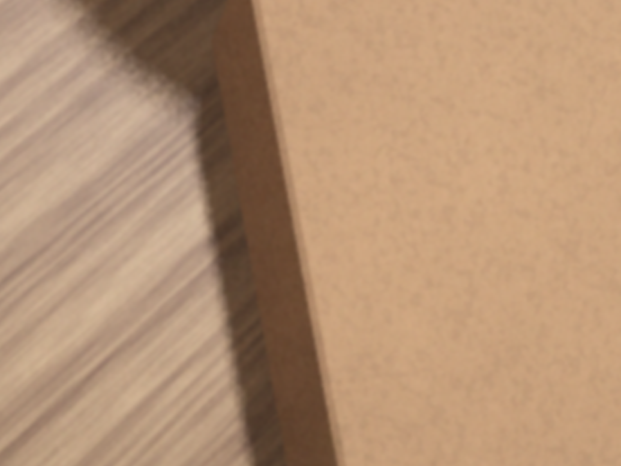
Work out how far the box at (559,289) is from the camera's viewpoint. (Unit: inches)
~5.9 inches.

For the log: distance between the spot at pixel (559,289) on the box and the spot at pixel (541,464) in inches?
~0.9 inches.

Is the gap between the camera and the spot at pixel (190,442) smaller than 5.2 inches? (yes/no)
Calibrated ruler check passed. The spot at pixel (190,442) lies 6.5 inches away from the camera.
No.

